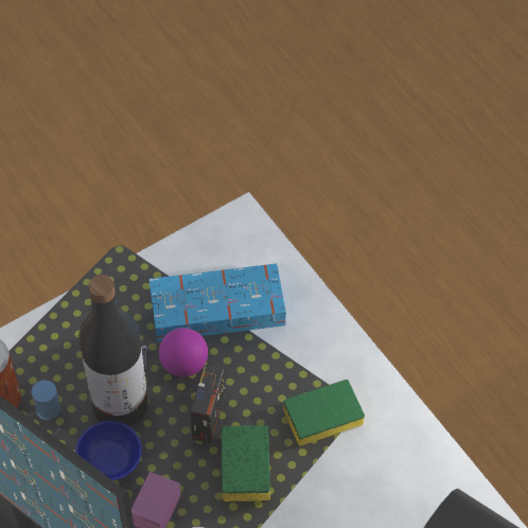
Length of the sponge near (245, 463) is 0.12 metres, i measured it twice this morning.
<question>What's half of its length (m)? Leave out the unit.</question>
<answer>0.06</answer>
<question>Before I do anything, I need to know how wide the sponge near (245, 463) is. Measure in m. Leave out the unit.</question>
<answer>0.07</answer>
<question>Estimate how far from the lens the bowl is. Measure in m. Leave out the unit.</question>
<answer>2.33</answer>
